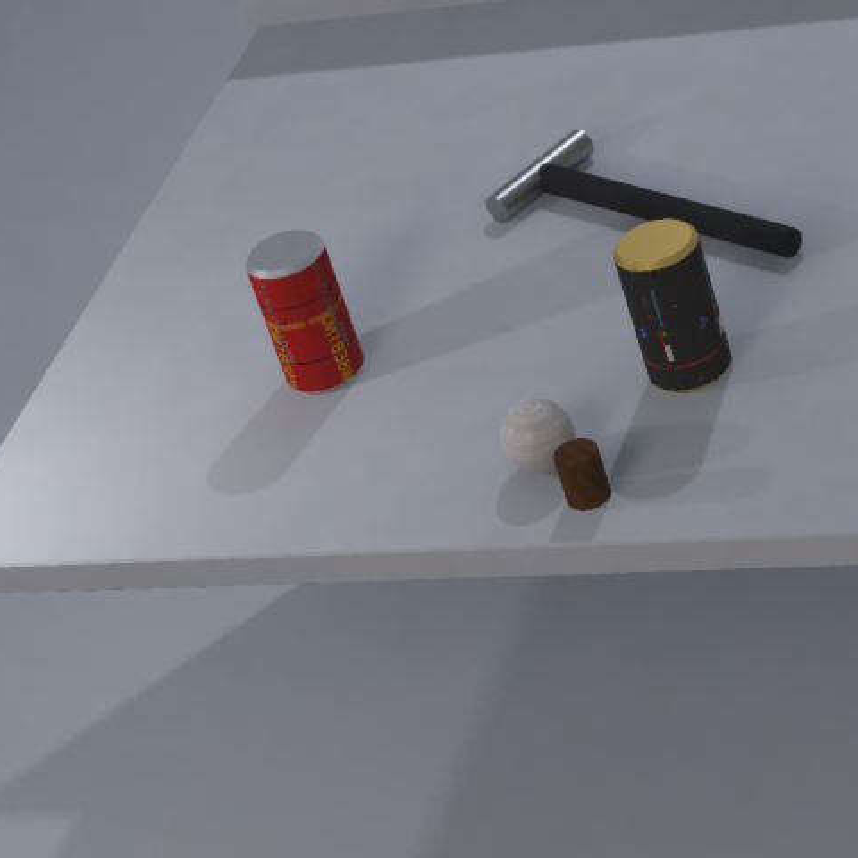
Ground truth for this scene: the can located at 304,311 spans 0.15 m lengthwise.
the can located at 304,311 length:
0.15 m
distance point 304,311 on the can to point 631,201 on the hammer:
0.35 m
